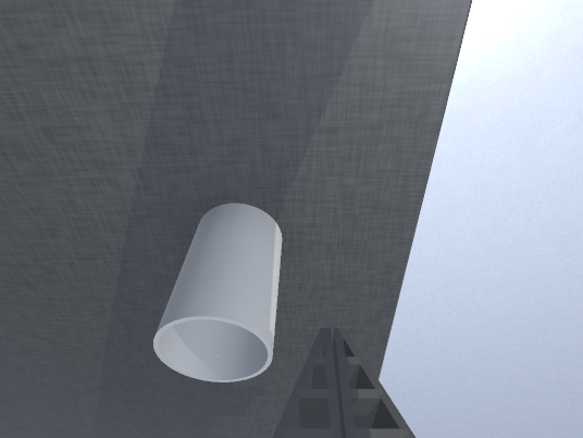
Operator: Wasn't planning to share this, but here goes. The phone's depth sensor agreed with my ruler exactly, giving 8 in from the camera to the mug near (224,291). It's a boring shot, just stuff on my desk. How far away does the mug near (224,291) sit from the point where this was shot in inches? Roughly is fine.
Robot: 8 in
